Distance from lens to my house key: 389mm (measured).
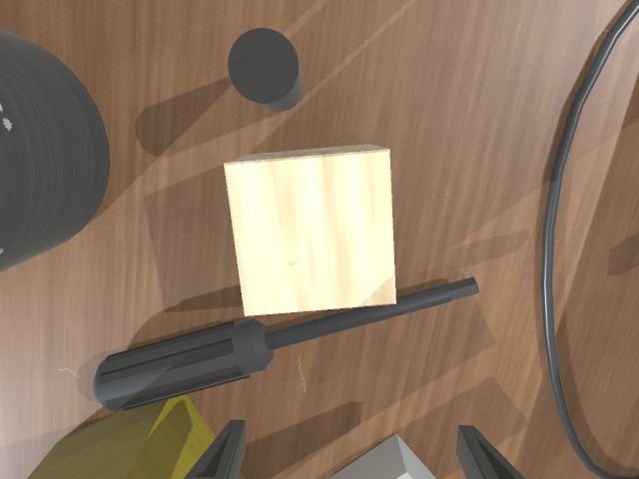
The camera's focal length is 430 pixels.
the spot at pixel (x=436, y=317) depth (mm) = 165
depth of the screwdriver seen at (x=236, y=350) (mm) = 146
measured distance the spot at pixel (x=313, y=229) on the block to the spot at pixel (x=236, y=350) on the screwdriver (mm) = 59
